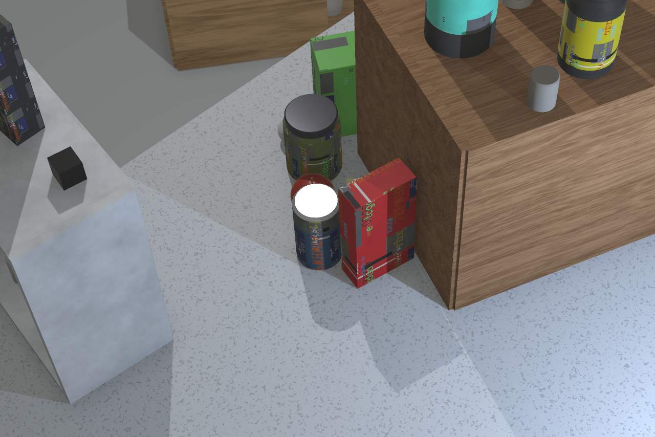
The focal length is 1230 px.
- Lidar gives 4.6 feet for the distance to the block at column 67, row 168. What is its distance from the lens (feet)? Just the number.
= 4.6
